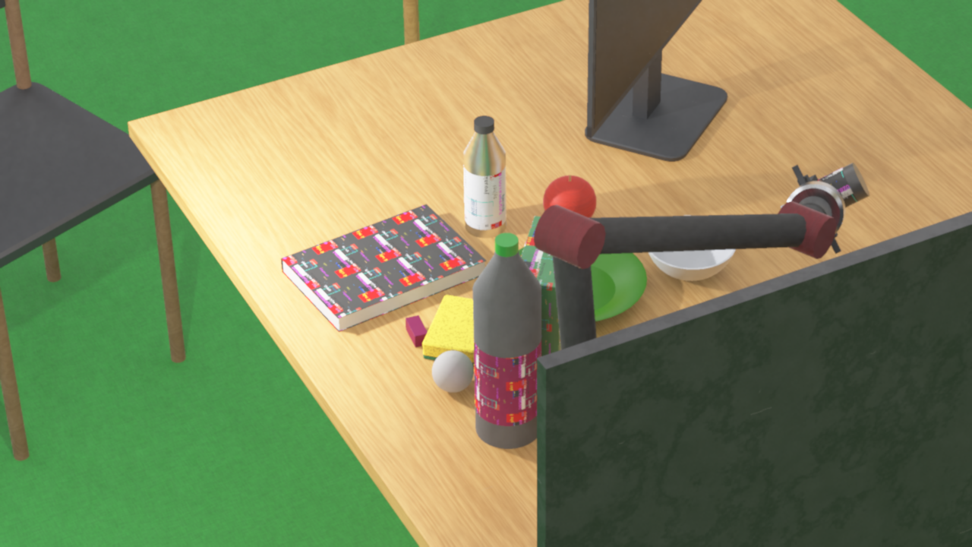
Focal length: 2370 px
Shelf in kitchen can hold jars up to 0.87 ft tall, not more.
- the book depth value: 11.2 ft
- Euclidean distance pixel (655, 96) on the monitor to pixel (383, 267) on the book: 2 ft
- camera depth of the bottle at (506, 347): 9.9 ft
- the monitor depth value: 12.3 ft
